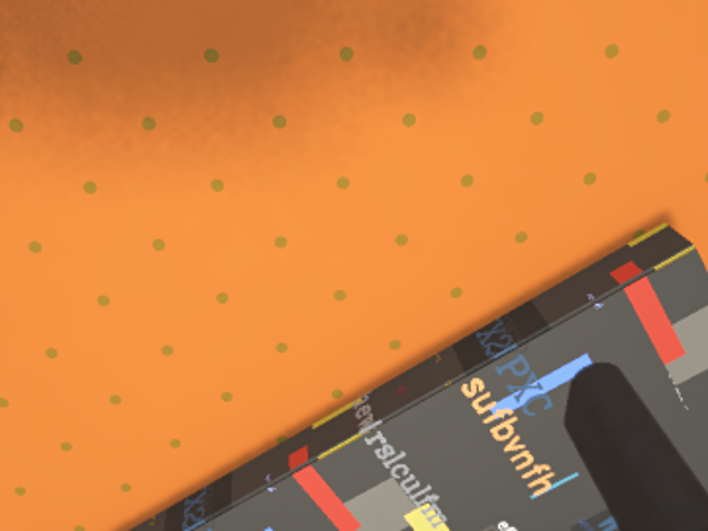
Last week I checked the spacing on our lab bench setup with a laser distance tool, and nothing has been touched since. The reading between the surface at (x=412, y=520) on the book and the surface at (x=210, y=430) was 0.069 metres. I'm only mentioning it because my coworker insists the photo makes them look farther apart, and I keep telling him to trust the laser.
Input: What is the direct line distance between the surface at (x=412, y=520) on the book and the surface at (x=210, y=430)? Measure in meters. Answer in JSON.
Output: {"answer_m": 0.069}
